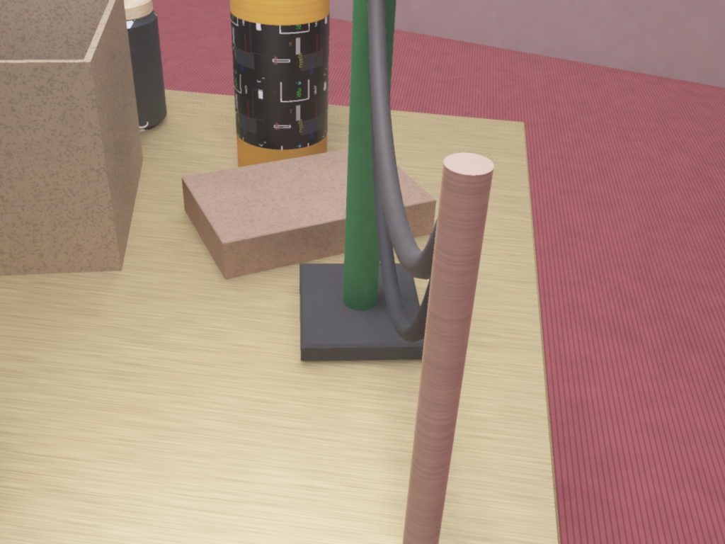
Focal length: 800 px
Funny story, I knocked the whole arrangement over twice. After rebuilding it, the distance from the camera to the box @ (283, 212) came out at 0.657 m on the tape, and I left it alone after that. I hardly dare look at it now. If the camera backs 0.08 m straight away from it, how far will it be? That would be 0.737 m.
